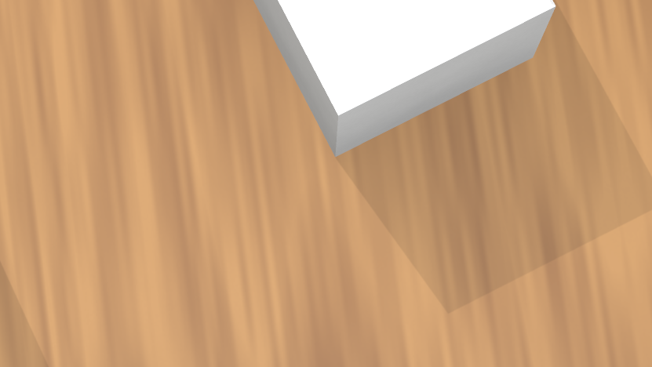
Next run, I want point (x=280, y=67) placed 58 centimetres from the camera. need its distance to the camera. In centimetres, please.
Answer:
56.5
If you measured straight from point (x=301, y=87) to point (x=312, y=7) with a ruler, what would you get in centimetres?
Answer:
4.8
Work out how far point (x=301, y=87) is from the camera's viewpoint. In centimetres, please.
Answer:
55.7
